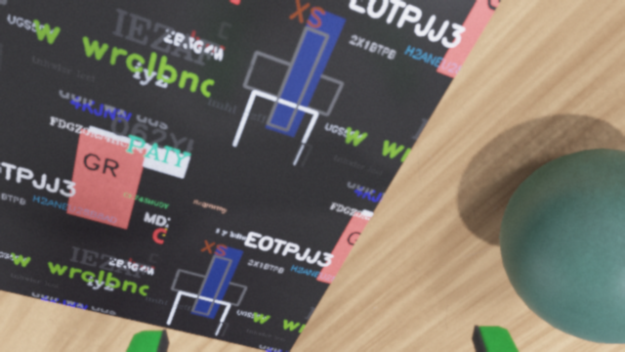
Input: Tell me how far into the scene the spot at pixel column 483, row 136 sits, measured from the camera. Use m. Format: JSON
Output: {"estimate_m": 0.198}
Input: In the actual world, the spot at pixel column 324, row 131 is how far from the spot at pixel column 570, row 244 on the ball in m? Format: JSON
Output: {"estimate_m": 0.083}
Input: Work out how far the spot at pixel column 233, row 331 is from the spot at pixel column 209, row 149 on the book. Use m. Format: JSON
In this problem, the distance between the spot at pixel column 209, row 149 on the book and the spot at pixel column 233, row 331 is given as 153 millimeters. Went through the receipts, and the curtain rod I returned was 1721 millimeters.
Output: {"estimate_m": 0.153}
